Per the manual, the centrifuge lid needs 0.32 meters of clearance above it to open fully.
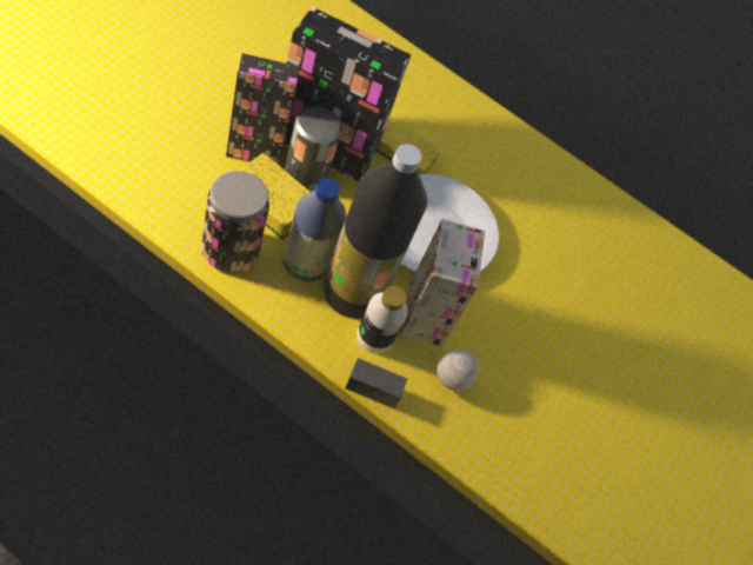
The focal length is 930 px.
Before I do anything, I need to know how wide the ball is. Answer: For the ball, the width is 0.053 meters.
